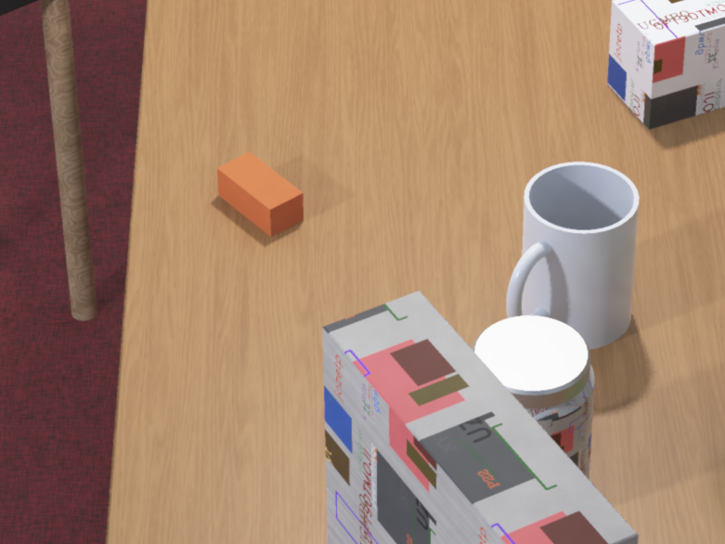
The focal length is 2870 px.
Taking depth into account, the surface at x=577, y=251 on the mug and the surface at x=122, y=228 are 1.46 m apart.
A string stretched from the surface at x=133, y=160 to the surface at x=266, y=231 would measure 1.36 m.
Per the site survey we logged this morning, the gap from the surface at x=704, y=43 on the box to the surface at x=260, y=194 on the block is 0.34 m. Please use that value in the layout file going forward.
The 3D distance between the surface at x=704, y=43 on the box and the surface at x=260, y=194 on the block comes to 0.34 m.
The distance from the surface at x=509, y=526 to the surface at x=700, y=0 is 0.84 m.
